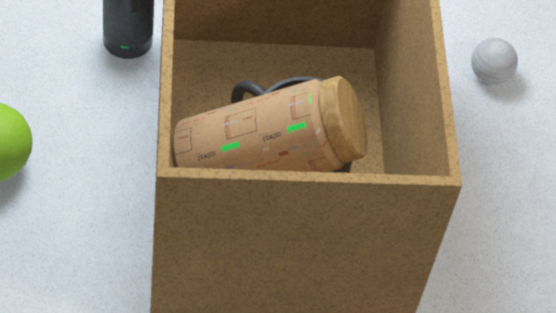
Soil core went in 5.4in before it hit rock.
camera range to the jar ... 38.3in
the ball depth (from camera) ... 47.9in
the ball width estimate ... 1.6in
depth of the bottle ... 45in
